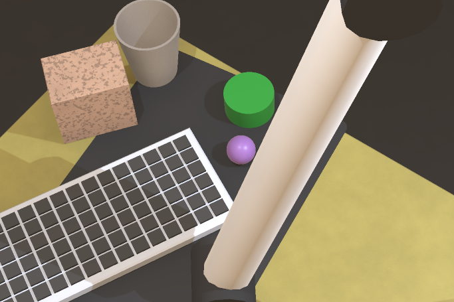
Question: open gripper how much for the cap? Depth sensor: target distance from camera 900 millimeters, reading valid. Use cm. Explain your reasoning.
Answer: Distance = 90.0 cm (given)
Edges: (224, 100), (274, 100)
Apparent size = 274 - 224 = 50 px
Focal length ≈ 1050 px
True size = distance * apparent size / focal length = 90.0 * 50 / 1050 = 4.3 cm
